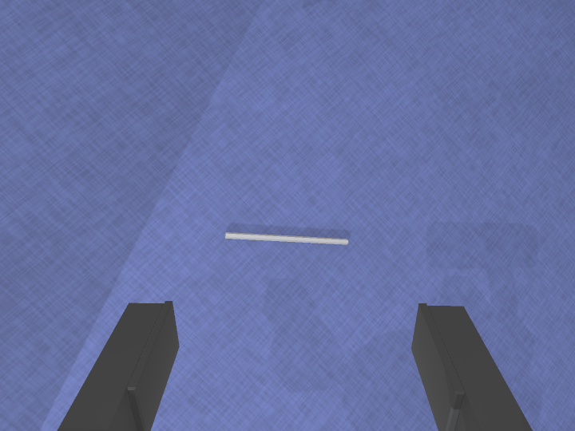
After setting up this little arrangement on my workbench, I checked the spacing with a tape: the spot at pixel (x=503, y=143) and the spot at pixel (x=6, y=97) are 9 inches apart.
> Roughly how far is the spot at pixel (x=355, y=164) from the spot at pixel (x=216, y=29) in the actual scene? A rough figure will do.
3 inches.
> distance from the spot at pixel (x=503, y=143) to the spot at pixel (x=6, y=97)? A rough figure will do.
9 inches.
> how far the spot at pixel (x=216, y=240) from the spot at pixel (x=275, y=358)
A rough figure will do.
2 inches.
